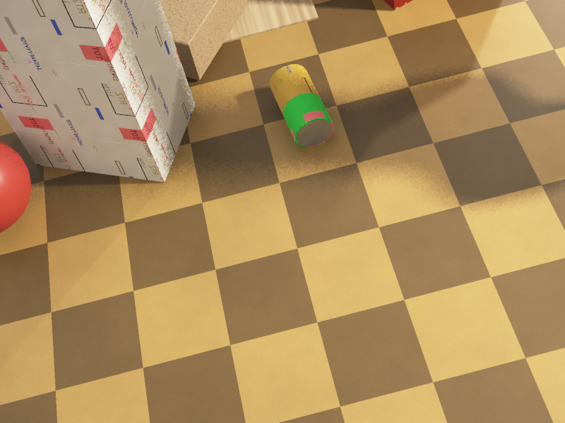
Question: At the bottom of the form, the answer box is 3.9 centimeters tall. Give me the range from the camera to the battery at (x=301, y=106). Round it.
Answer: 48 centimeters.

